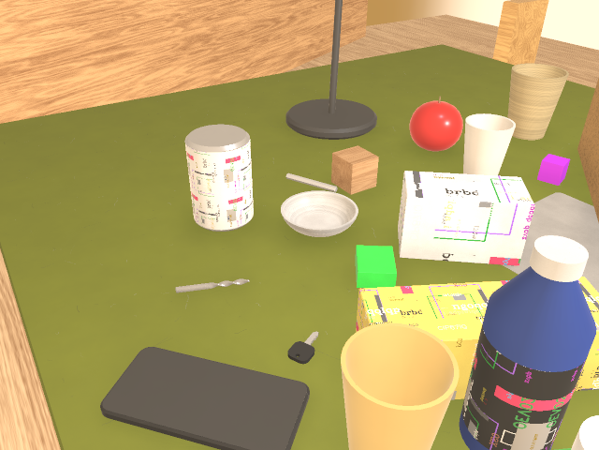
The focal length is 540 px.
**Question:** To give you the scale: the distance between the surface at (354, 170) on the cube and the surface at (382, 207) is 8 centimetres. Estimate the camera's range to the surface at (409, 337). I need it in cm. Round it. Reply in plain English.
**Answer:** The camera is 48 centimetres from the surface at (409, 337).

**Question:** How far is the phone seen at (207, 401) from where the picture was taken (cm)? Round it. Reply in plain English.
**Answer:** The camera is 55 centimetres from the phone seen at (207, 401).

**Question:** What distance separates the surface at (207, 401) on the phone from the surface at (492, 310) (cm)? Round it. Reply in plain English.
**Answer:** It comes to 29 centimetres.

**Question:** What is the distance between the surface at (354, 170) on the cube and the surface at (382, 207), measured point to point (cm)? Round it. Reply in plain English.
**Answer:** 8 centimetres

